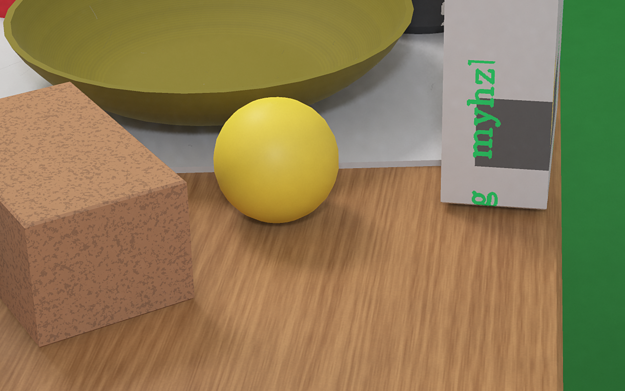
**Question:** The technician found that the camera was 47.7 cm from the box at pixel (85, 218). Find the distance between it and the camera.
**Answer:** It's 47.7 cm, as stated.

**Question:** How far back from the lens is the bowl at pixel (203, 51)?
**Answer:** That's 68 cm.

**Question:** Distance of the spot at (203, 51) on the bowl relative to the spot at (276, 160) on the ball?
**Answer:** I get 16.4 cm.

